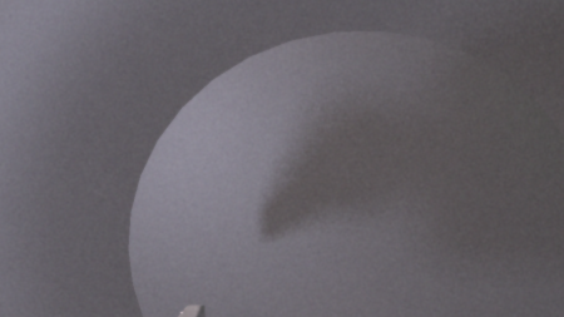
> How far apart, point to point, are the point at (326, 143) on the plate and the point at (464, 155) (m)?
0.033 meters
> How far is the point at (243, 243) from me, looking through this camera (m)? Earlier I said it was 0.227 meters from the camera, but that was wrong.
0.128 meters
